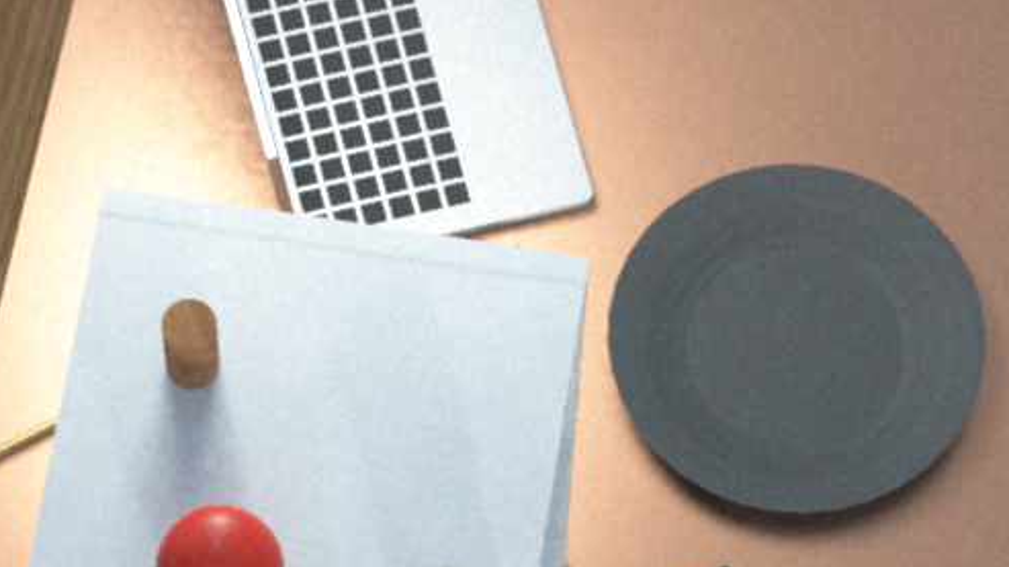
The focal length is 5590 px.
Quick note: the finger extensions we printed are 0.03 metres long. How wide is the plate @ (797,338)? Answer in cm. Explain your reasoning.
Distance from the camera ≈ 367.8 cm
Opposite edges: (608, 337), (985, 337)
Apparent span = 985 − 608 = 377 px
Actual span = distance from the camera × apparent span ÷ focal length = 367.8 × 377 ÷ 5590 = 24.8 cm
